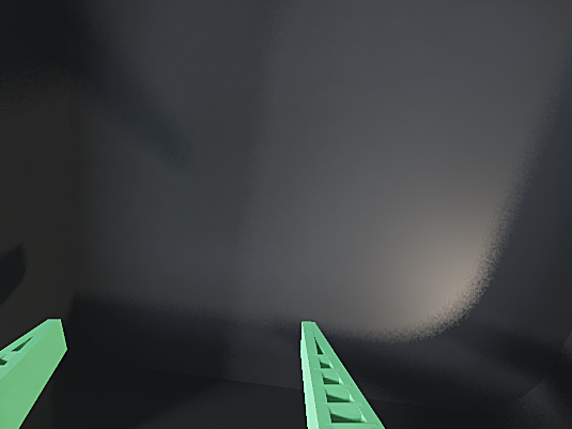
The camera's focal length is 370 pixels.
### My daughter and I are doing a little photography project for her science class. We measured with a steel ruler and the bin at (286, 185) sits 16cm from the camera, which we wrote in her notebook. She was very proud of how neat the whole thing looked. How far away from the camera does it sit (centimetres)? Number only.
16

